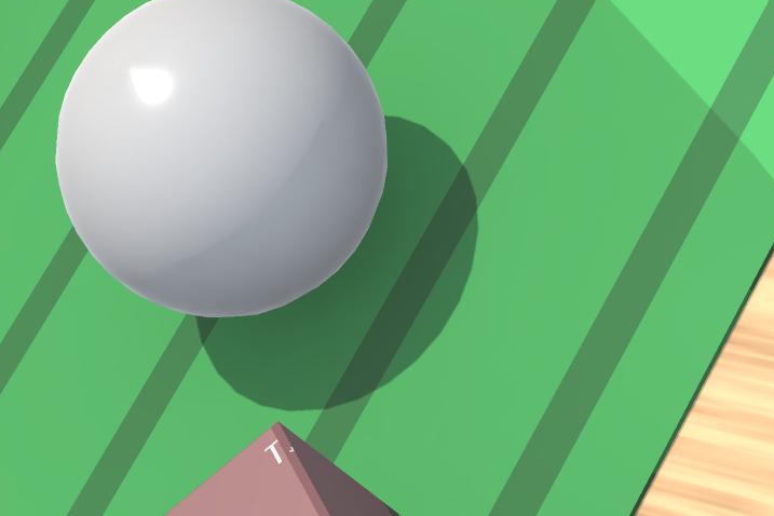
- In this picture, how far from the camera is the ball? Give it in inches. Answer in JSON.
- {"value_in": 10.2}
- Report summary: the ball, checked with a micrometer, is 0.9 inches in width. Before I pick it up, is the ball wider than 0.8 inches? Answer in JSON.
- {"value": true}
